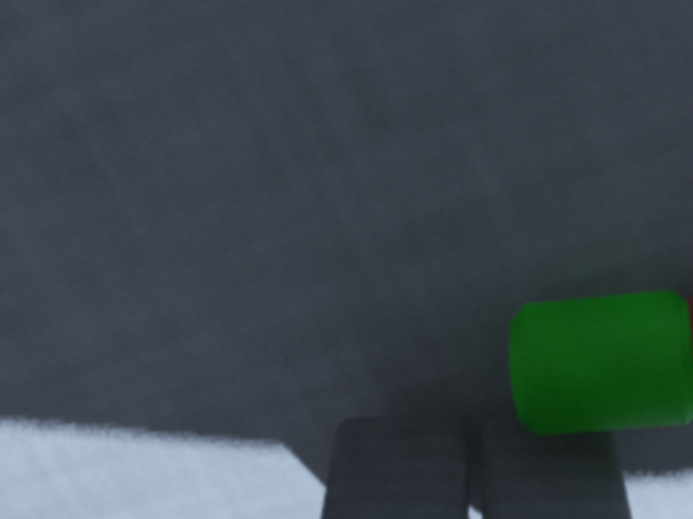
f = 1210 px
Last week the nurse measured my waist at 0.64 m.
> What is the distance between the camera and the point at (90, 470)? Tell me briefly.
Its depth is about 0.109 m.
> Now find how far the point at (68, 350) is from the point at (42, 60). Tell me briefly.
It comes to 0.025 m.
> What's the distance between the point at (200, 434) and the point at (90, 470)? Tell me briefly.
It comes to 0.011 m.
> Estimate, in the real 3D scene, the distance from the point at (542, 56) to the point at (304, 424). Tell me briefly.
Approximately 0.038 m.
